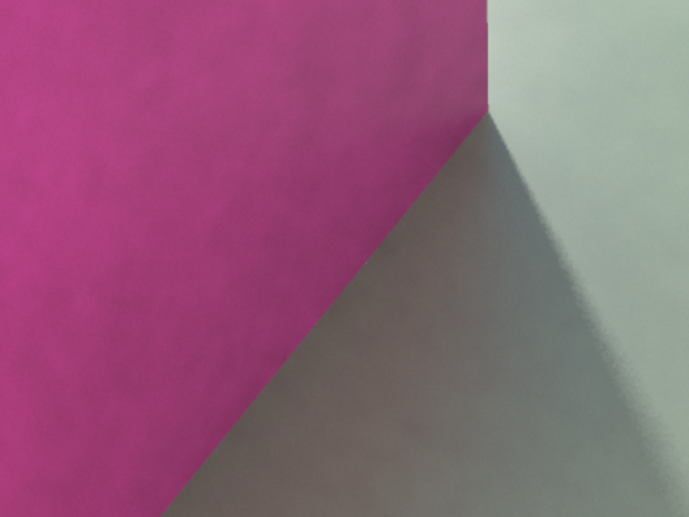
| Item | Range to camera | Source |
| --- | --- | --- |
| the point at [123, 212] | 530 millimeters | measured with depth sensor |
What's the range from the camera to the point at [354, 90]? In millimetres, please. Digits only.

624

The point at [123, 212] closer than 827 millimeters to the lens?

Yes

